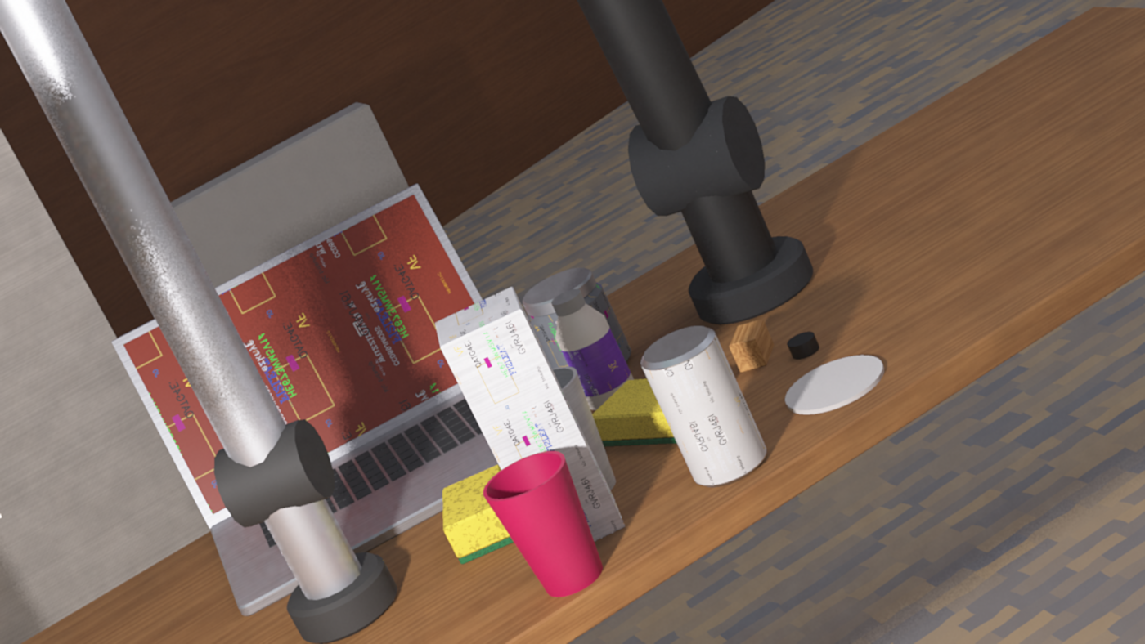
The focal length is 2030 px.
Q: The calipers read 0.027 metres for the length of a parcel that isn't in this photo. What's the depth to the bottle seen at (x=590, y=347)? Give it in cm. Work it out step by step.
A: Actual size ≈ 10.9 cm
Opposite edges: (563, 292), (612, 395)
Size in pixels = √((612 - 563)² + (395 - 292)²) = 114 px
Distance from the camera = focal length · actual size / size in pixels = 2030 · 10.9 / 114 = 194.1 cm
